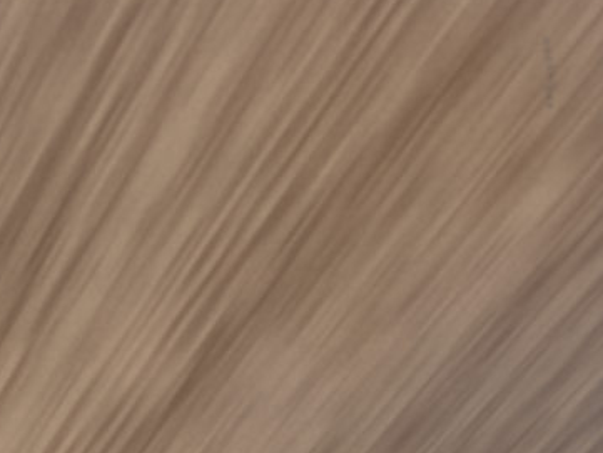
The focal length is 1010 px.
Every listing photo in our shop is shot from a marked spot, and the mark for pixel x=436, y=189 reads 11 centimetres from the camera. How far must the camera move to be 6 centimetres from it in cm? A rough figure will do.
5
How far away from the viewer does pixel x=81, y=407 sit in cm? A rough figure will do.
13
